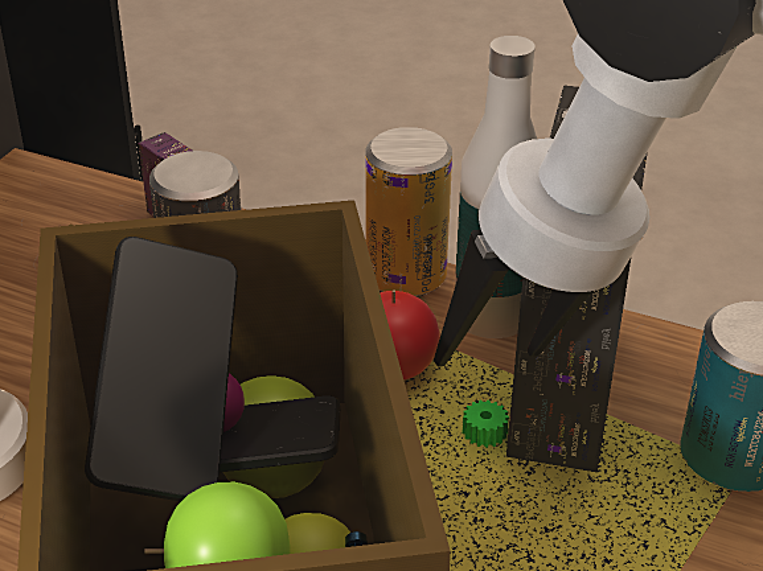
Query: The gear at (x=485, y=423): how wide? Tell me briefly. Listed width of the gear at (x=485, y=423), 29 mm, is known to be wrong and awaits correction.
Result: Roughly 30 mm.
